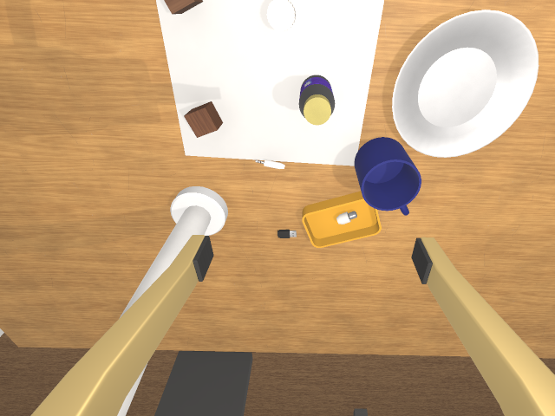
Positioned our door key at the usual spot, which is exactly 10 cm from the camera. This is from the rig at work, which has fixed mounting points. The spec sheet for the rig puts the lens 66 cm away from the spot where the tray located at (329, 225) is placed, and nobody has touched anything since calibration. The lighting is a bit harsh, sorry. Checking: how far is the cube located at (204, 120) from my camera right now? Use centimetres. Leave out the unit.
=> 51
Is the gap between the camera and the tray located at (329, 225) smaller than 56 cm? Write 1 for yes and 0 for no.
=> 0
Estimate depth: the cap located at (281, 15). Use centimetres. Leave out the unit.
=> 42
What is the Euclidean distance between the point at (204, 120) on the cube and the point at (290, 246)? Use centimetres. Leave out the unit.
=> 35
